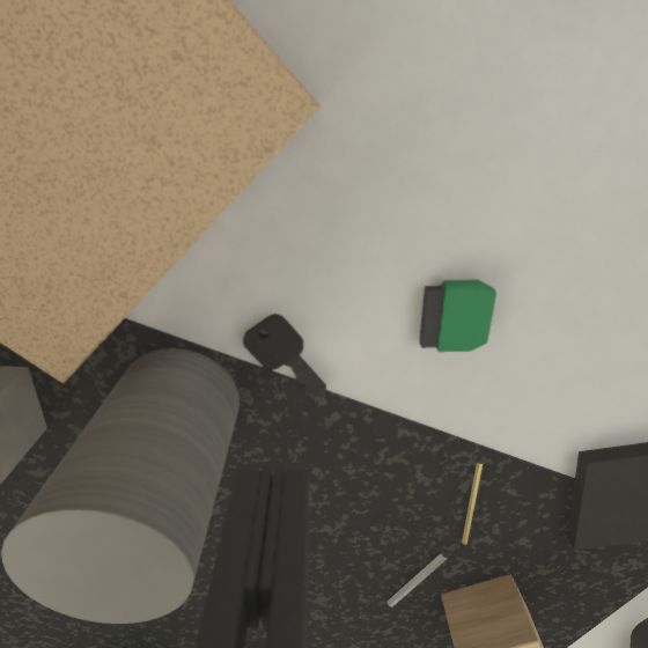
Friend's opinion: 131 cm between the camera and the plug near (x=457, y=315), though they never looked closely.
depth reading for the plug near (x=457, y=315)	17 cm
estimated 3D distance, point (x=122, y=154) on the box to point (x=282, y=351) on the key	9 cm
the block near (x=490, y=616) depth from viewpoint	24 cm
